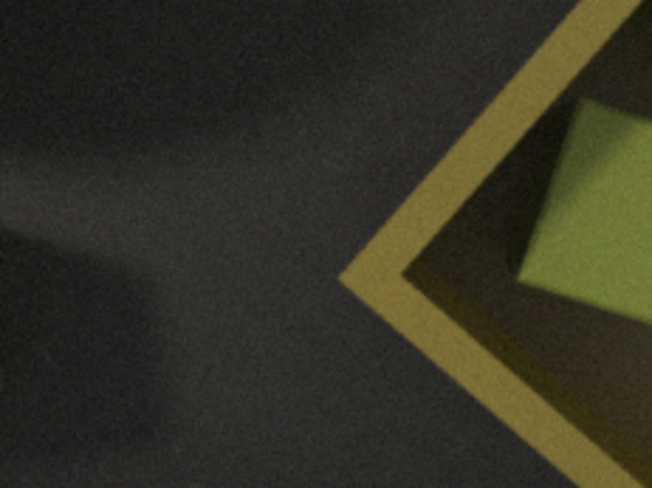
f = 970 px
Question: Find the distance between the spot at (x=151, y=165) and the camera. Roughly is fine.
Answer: About 9 inches

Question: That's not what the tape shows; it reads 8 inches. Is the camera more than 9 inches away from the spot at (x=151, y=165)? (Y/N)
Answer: N

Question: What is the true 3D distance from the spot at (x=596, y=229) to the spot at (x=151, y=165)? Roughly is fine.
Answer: About 4 inches

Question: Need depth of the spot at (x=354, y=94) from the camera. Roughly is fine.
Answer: About 8 inches

